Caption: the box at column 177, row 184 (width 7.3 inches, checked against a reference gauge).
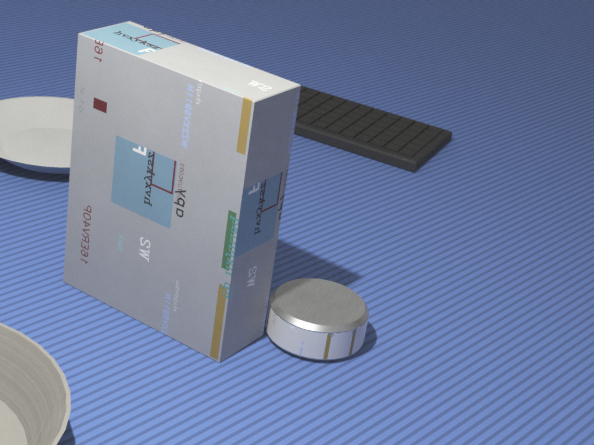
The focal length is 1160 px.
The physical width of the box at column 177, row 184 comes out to 7.3 inches.
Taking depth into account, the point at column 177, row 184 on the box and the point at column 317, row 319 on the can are 6.4 inches apart.
